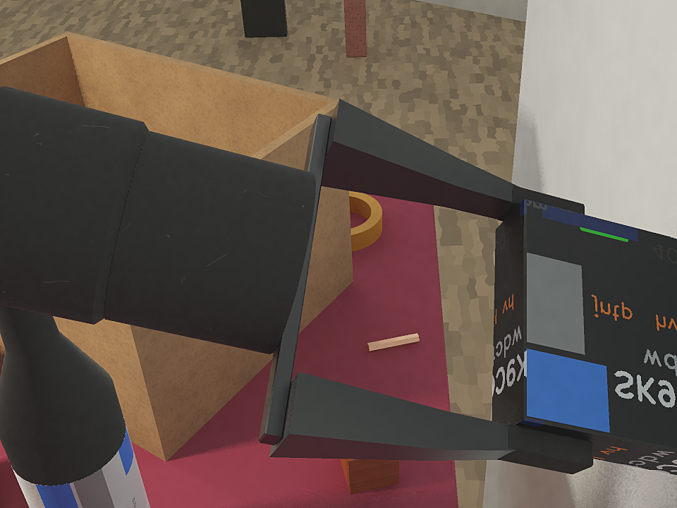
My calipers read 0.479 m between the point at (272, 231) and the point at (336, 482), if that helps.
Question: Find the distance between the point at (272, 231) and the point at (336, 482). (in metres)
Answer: 0.479 m

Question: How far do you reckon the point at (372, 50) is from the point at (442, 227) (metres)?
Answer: 1.364 m

